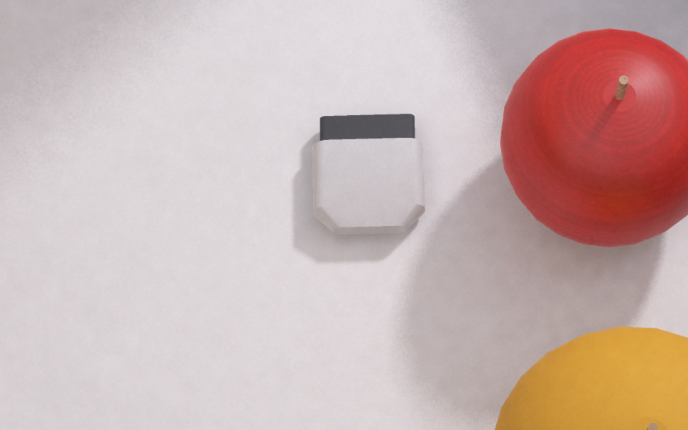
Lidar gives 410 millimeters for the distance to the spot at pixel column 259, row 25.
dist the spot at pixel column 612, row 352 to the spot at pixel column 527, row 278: 54 millimeters
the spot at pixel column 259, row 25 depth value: 410 millimeters
